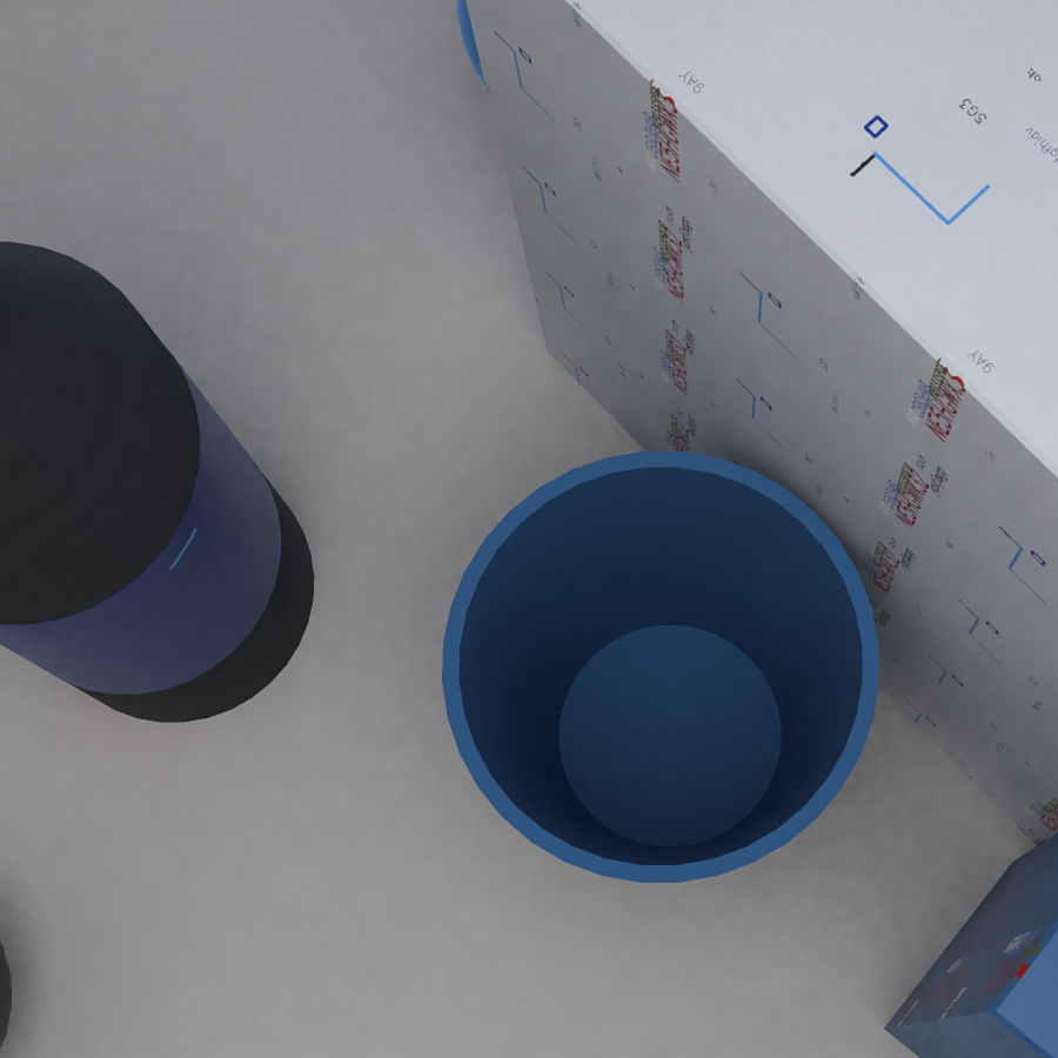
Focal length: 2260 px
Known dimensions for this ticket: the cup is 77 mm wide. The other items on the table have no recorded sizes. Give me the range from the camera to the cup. about 491 mm
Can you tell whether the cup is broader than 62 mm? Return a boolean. true
